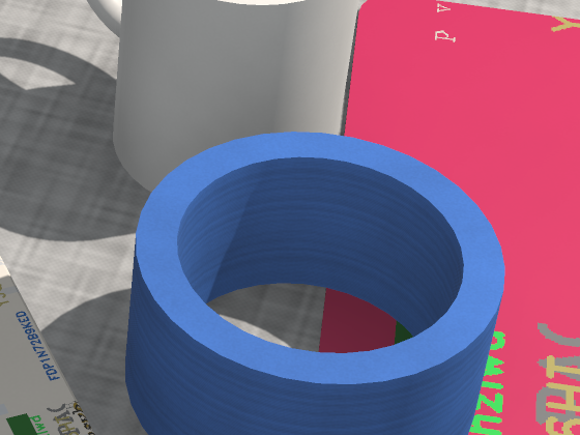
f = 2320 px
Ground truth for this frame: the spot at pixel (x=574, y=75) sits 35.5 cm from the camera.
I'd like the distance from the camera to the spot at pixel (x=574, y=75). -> 35.5 cm.
